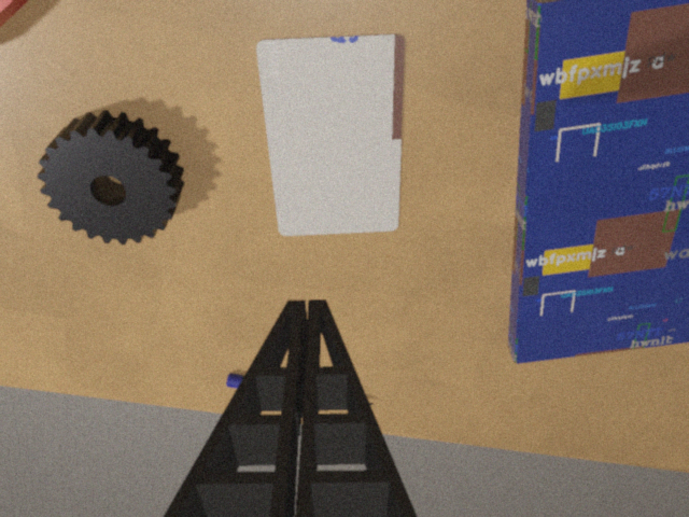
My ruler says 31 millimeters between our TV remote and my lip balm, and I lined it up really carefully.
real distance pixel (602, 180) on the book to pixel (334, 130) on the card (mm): 111
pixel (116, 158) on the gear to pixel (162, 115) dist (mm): 25
